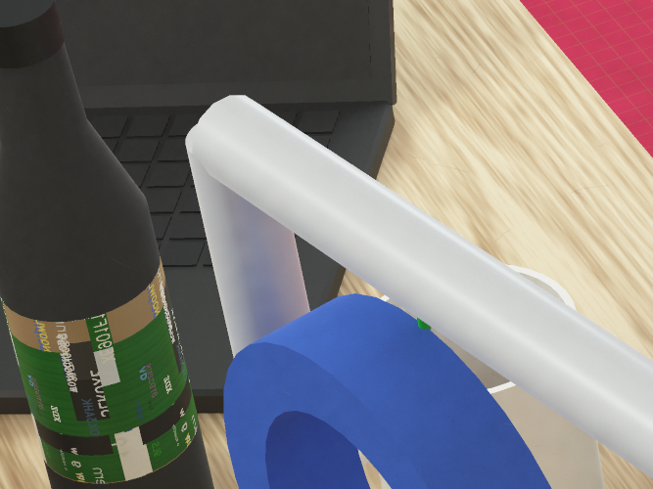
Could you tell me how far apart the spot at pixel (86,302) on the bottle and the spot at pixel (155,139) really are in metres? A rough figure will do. ~0.29 meters
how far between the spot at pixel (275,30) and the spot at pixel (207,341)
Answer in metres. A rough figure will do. ~0.19 meters
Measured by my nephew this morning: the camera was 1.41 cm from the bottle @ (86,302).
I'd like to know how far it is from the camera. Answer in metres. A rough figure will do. Roughly 1.41 meters. The 1.41 cm figure must have the wrong number or unit.
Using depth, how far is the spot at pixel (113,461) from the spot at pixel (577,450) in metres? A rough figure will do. ~0.17 meters
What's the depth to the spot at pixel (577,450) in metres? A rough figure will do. ~1.4 meters
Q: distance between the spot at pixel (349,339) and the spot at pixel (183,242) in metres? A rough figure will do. ~0.79 meters
